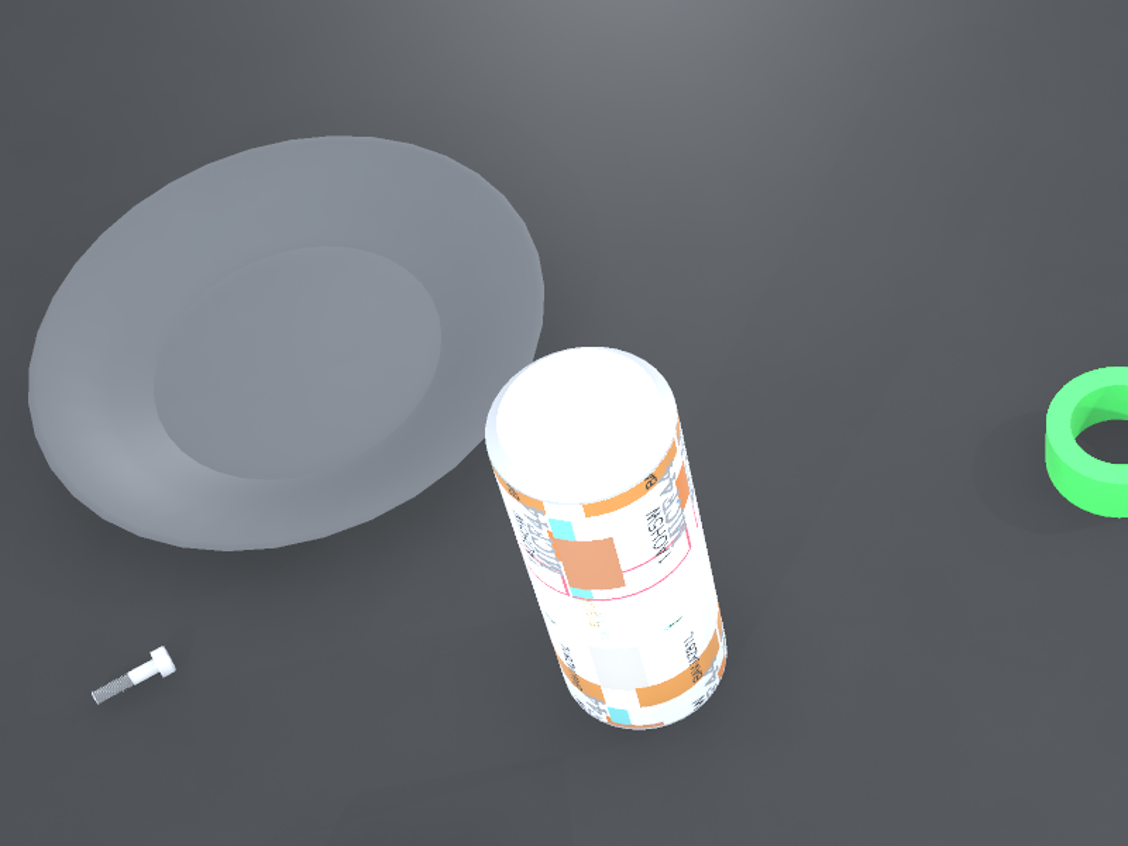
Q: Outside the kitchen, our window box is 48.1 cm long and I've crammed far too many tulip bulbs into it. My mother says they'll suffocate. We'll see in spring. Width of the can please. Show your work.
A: Distance from the camera ≈ 59.1 cm
Endpoints: (525, 560), (698, 516)
Span in pixels = √((698 − 525)² + (560 − 516)²) = 179 px
Focal length ≈ 2080 px
True span = distance from the camera × span in pixels / focal length = 59.1 × 179 / 2080 = 5.1 cm
